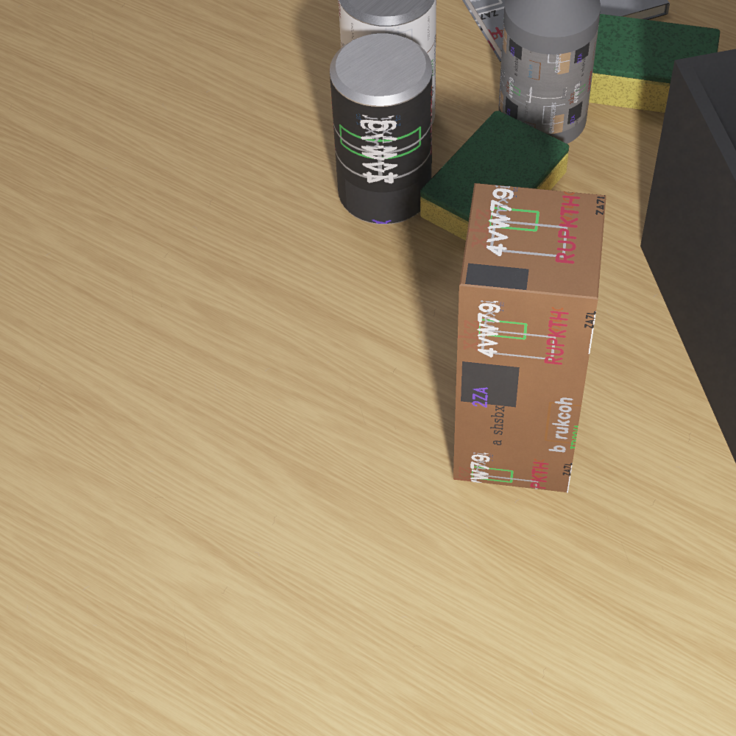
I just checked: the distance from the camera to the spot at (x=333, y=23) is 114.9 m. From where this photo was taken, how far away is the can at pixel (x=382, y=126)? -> It's roughly 94.6 cm from the lens.
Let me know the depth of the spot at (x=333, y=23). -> It looks closer to 114.9 cm, so I'd double-check that 114.9 m.
